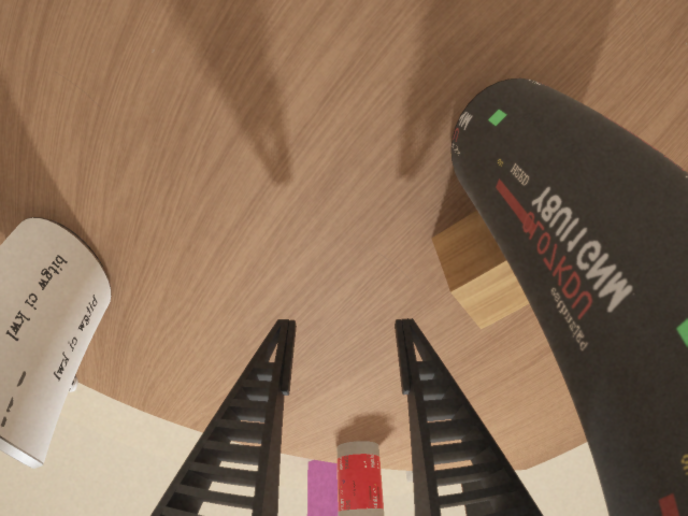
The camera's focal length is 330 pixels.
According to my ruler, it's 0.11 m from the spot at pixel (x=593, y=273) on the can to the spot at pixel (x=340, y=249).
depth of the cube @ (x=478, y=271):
0.114 m
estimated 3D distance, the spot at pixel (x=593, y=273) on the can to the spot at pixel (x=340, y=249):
0.11 m
